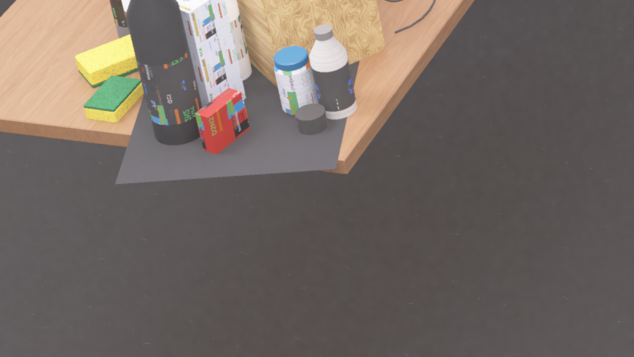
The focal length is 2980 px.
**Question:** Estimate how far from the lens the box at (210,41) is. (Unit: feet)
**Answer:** 15.9 ft

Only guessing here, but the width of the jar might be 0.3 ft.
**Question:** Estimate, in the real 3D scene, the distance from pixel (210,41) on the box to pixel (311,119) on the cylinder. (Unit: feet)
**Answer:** 0.7 ft

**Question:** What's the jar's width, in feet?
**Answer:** 0.2 ft

